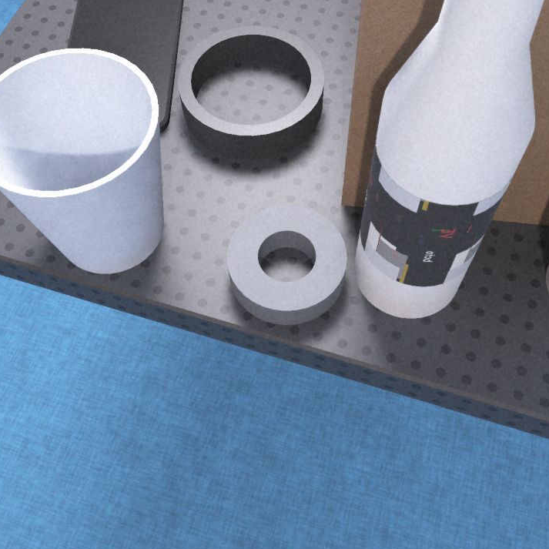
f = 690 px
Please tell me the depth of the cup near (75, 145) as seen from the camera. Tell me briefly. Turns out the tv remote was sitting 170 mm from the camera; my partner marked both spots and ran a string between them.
About 388 mm from the camera.
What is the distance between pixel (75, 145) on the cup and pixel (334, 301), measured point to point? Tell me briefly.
roughly 171 mm
